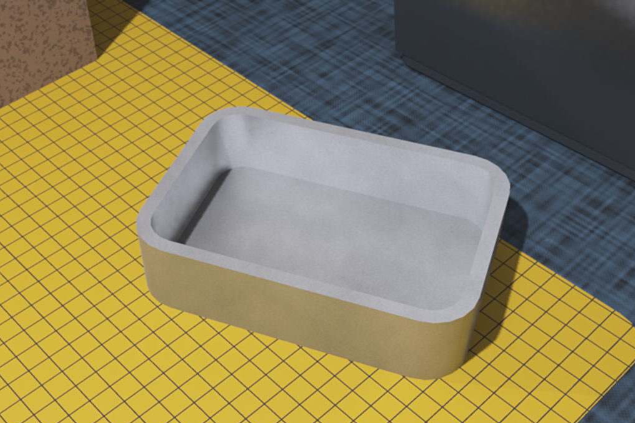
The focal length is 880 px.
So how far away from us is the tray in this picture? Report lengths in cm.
38.4
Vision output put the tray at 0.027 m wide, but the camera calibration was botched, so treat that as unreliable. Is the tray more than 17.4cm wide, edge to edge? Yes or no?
no
